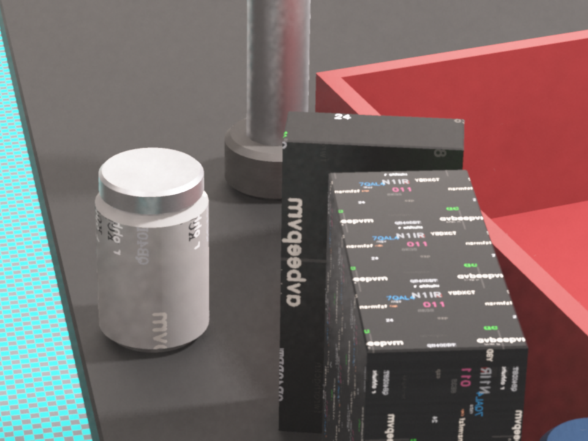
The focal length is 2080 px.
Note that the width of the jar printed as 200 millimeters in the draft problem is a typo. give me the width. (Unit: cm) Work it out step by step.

Distance ~ 118.4 cm
Endpoints: (97, 252), (208, 248)
Span in pixels = sqrt((208 - 97)**2 + (252 - 248)**2) = 111 px
Real span = distance * span in pixels / focal length = 118.4 * 111 / 2080 = 6.3 cm
